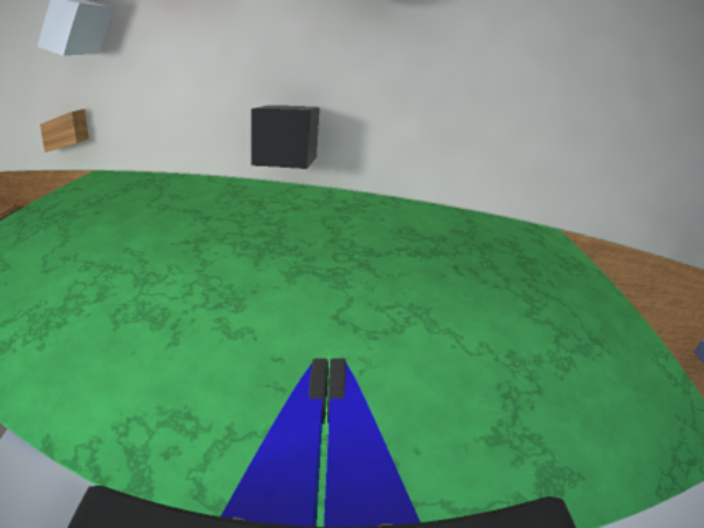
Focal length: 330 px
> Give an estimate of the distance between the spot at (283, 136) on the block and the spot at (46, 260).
739 millimeters
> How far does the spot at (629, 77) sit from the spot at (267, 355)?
548 millimeters
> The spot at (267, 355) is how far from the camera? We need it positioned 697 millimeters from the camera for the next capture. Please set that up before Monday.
450 millimeters
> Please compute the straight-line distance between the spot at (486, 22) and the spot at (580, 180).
168 millimeters
